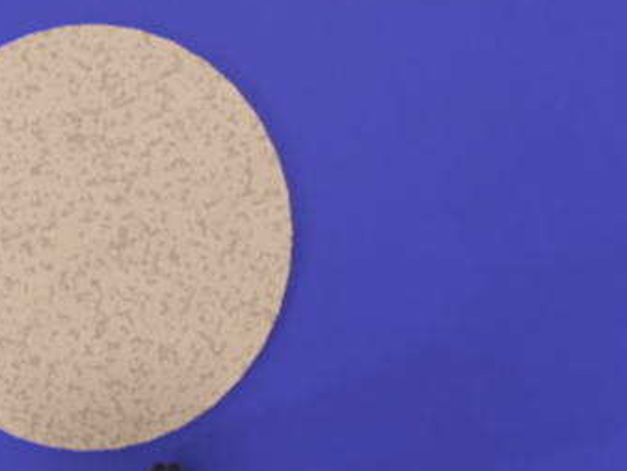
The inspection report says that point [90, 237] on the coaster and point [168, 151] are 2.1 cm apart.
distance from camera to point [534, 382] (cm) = 10.3
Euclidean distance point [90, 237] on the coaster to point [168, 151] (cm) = 2.1
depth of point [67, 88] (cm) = 8.2
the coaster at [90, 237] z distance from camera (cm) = 8.3
